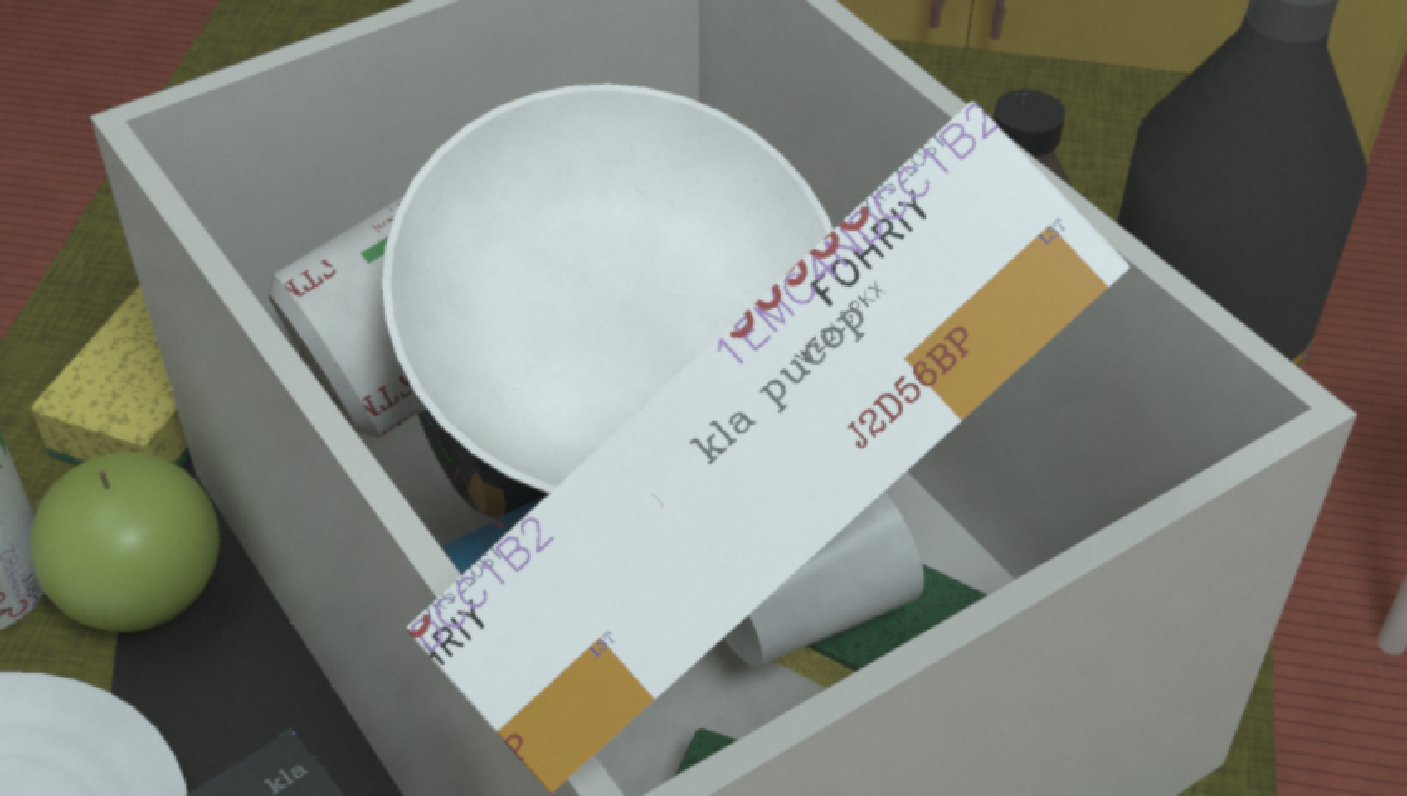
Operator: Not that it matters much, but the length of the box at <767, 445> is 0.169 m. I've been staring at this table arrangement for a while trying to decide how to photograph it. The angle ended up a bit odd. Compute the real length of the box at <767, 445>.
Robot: 0.169 m
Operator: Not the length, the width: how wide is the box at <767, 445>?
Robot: ~0.048 m
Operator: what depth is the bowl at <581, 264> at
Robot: ~0.608 m
